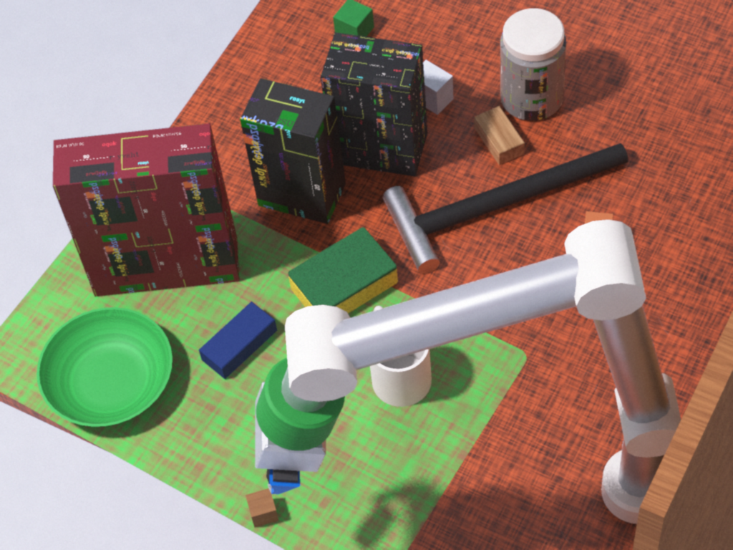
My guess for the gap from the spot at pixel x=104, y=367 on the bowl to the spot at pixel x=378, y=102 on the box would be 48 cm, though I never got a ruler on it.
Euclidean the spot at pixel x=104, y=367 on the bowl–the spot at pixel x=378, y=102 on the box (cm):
43
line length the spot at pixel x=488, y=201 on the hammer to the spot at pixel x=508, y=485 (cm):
35
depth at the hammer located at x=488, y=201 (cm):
195
